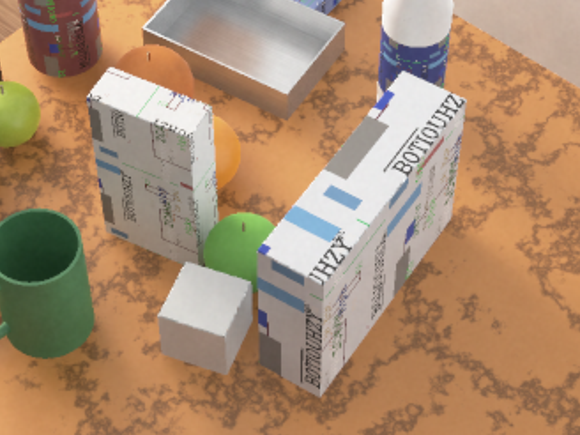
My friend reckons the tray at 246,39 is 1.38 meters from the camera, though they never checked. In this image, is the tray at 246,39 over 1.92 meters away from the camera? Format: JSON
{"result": false}
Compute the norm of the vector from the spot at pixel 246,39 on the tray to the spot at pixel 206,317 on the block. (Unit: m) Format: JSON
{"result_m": 0.36}
